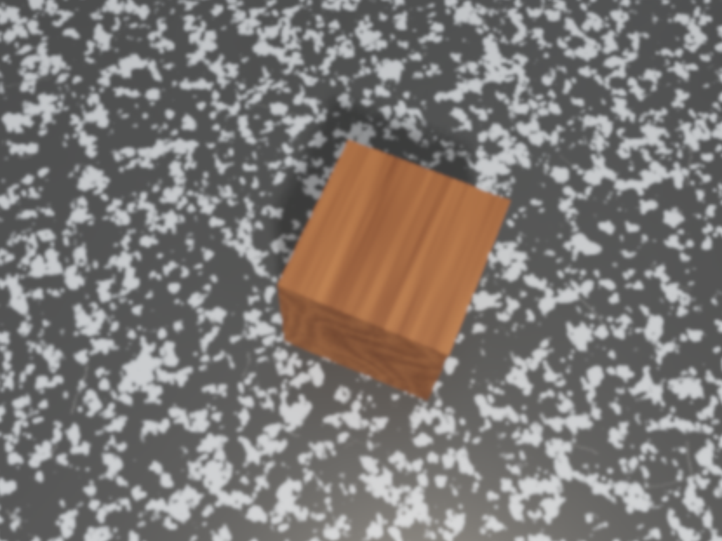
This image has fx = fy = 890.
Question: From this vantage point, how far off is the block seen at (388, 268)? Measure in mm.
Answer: 224 millimetres

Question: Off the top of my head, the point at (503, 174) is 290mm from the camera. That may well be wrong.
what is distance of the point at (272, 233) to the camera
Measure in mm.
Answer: 276 millimetres

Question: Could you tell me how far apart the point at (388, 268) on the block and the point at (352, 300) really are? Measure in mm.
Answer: 13 millimetres

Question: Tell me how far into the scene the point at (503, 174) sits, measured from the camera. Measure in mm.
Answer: 288 millimetres

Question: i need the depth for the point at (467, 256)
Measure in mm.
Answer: 226 millimetres

